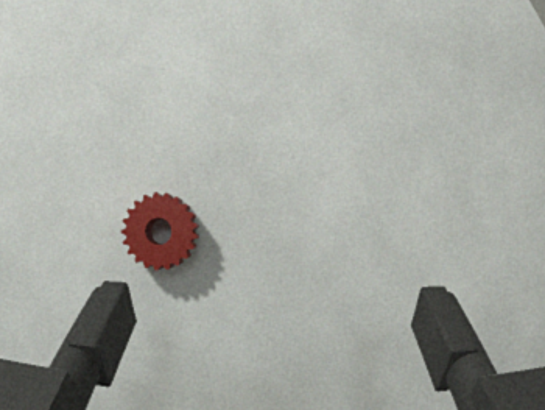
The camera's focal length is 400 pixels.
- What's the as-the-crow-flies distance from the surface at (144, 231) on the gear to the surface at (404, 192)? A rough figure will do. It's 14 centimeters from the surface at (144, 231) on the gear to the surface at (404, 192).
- 14 centimeters
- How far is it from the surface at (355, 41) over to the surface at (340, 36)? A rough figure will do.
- 1 centimeter
